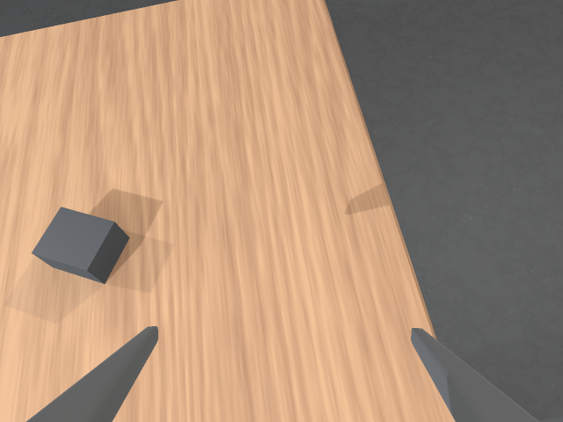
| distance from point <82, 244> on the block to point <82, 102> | 0.139 m. |
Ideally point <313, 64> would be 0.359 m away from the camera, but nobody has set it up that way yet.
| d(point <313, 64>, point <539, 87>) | 1.329 m. |
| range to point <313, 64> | 0.329 m. |
